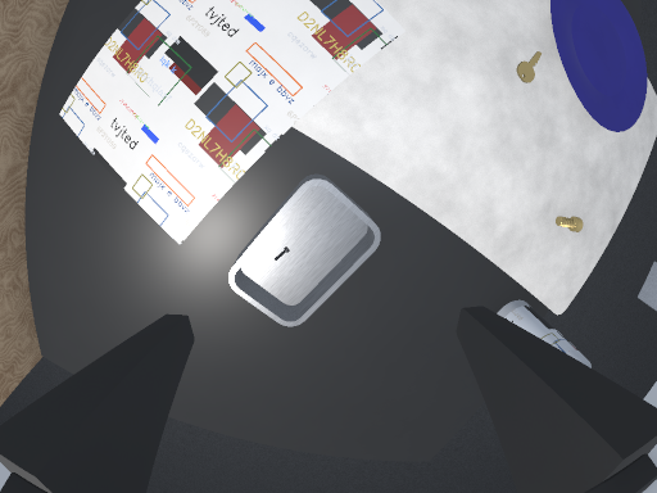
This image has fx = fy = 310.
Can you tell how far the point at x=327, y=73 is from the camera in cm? It's about 23.9 cm away.
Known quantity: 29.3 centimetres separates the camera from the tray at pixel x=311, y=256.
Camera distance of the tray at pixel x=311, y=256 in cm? It's 29.3 cm, as stated.
